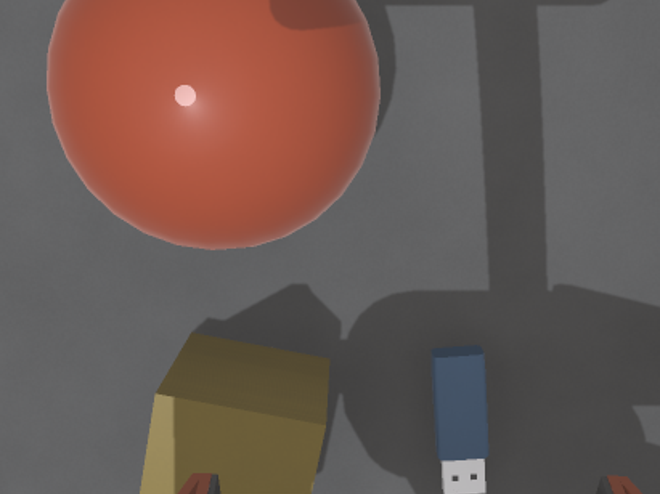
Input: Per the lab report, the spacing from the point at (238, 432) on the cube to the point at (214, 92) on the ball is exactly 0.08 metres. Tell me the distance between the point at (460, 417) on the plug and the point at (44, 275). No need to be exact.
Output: ~0.12 metres
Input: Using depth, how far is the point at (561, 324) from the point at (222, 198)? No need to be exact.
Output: ~0.11 metres
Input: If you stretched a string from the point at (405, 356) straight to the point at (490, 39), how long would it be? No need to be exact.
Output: ~0.09 metres
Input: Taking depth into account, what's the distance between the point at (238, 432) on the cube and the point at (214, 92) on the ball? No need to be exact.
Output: 0.08 metres
